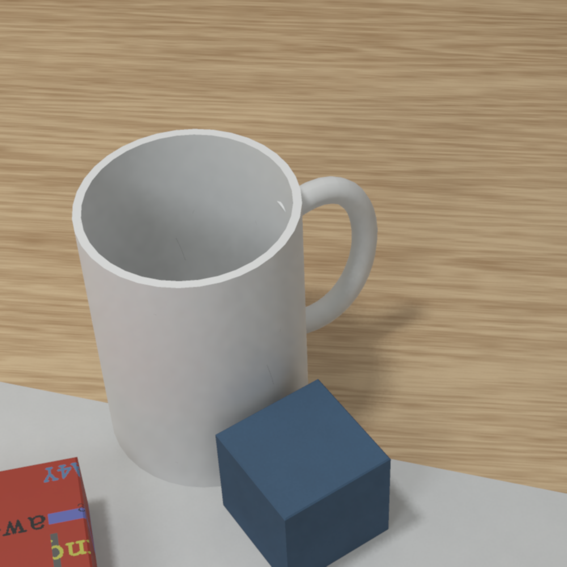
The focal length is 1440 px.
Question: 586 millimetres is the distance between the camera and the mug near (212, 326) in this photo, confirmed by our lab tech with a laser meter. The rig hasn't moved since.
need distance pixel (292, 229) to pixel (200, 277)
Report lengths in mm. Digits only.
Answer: 119

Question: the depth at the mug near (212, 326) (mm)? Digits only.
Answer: 586

